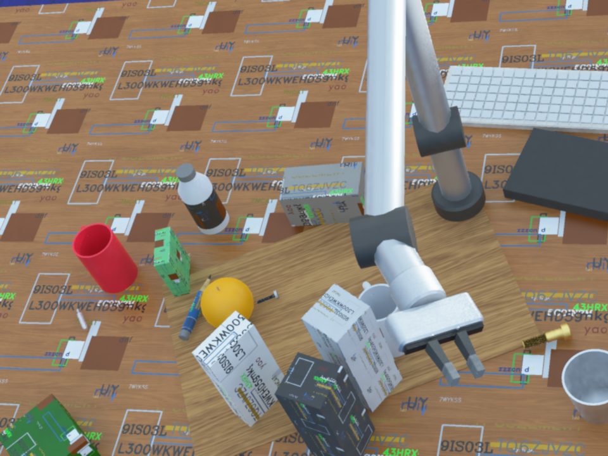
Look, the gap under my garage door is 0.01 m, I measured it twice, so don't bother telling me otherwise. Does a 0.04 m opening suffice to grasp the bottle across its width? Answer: no
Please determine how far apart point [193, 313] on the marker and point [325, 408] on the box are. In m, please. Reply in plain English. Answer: About 0.42 m apart.
